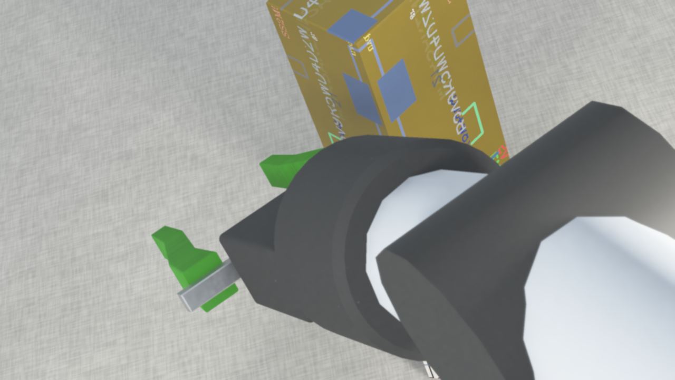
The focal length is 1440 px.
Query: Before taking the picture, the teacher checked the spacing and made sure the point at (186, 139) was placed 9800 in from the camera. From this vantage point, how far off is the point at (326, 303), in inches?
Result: Approximately 18.7 in.
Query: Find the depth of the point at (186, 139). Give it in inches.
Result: About 38.1 in, going by the photo. Is 9800 in a typo?
